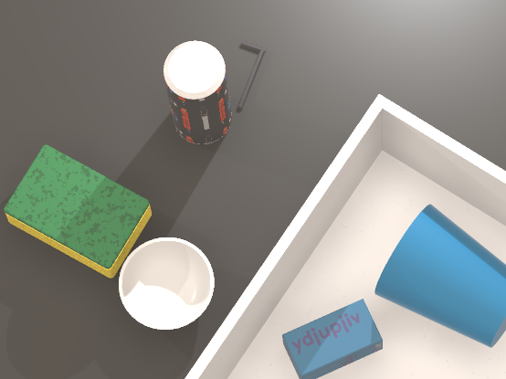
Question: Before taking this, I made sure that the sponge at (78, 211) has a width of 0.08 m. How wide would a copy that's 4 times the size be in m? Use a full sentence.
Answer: Going by the figure you gave, it's 0.32 m.

